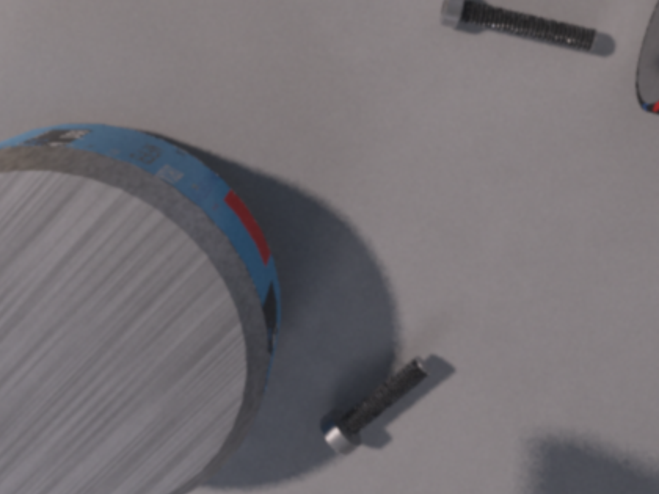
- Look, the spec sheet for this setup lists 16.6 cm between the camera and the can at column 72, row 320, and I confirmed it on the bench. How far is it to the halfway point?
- 8.3 cm
